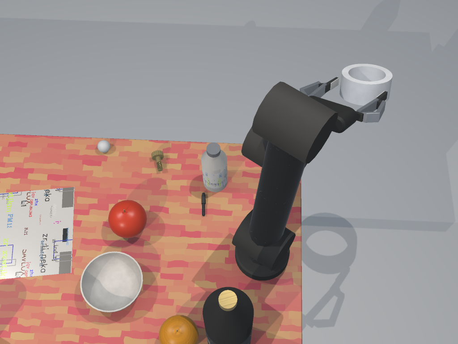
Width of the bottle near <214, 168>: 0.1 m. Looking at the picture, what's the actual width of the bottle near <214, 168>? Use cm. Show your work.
Real size = 10.0 cm (your figure)
No estimate is needed, so the answer is 10.0 cm.
